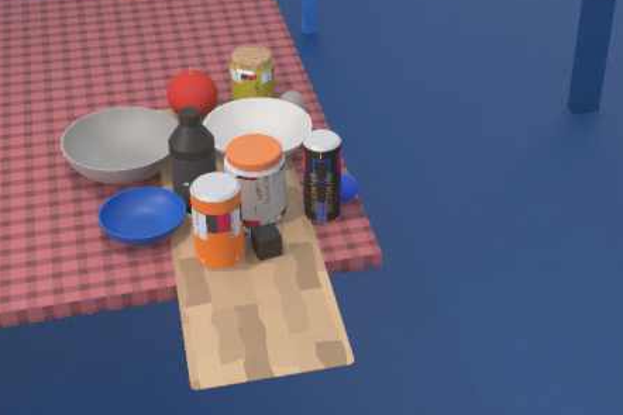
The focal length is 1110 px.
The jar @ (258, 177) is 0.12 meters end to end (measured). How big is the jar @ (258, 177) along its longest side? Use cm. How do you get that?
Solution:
Actual size ≈ 12.0 cm (given)
No estimate is needed, so the answer is 12.0 cm.
